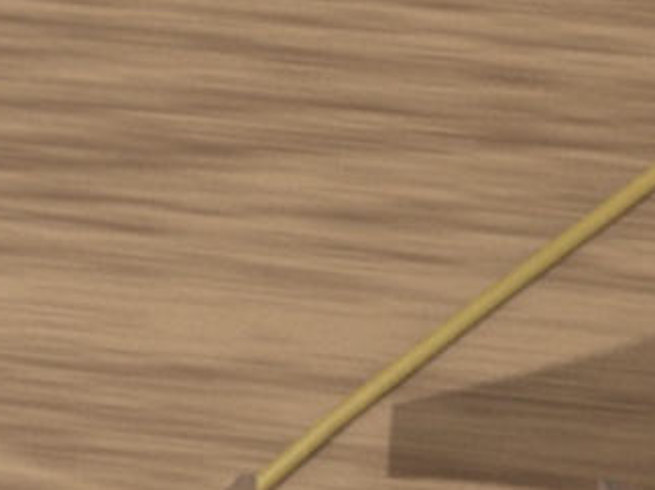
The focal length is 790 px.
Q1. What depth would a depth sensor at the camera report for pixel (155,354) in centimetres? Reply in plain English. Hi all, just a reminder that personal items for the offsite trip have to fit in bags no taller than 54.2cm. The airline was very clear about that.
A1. 20.4 cm from the camera.

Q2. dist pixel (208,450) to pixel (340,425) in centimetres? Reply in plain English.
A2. Roughly 3.4 cm in a straight line.

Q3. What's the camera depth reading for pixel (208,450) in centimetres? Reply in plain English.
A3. Approximately 20.4 cm.

